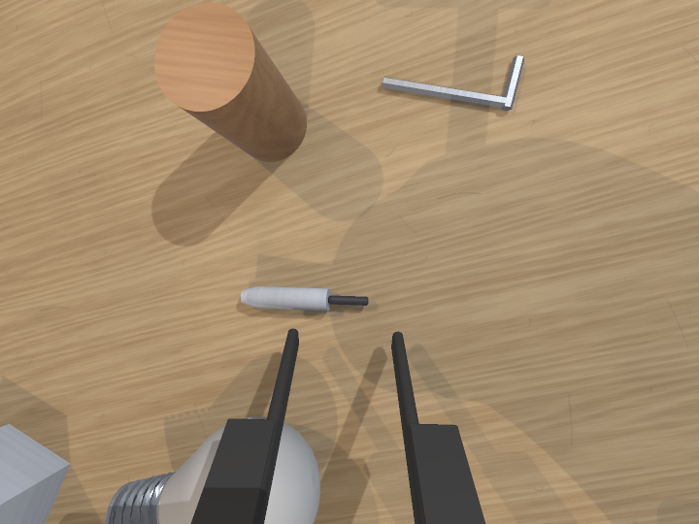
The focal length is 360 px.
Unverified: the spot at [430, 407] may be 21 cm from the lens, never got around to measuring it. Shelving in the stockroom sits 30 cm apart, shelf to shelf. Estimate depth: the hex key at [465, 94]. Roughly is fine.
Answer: The distance from the camera to the hex key at [465, 94] is 16 cm.
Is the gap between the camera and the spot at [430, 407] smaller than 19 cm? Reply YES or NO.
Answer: YES
